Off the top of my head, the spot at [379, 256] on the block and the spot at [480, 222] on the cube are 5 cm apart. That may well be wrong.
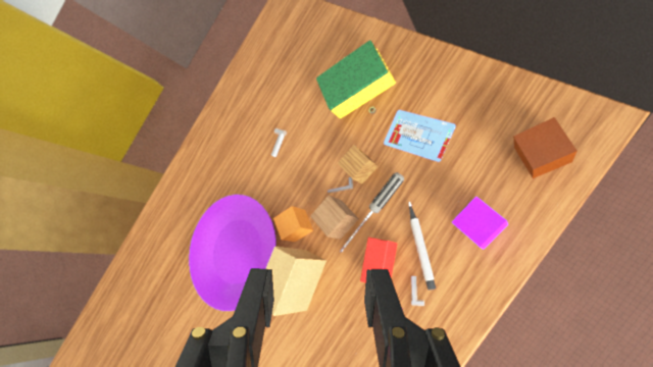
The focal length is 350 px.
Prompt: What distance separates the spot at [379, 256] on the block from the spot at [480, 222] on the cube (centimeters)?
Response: The distance from the spot at [379, 256] on the block to the spot at [480, 222] on the cube is 12.4 centimetres.

